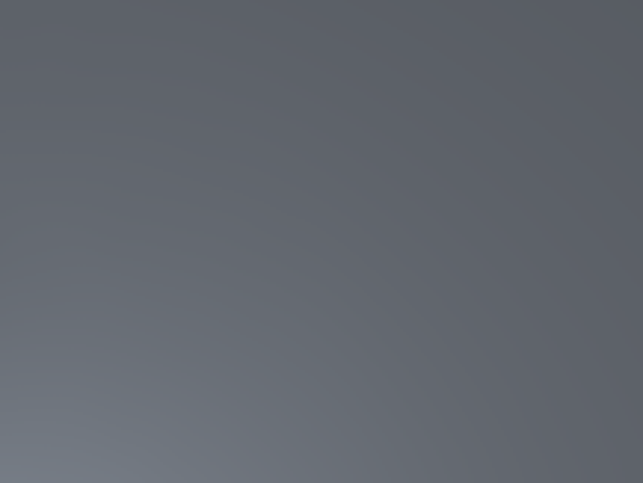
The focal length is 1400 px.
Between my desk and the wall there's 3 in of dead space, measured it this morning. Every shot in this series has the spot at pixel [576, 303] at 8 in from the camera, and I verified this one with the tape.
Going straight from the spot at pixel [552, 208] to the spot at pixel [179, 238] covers 2 in.
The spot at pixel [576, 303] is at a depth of 8 in.
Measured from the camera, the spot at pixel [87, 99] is 9 in away.
